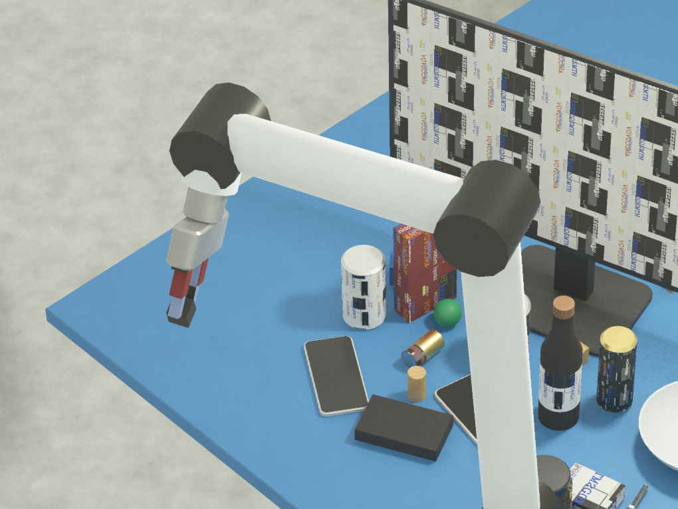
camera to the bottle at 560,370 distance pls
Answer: The depth is 3.95 m.
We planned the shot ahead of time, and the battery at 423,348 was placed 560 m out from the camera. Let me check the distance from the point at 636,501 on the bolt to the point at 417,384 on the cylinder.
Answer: I'd say 0.37 m.
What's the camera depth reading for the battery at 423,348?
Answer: It looks closer to 4.12 m, so I'd double-check that 560 m.
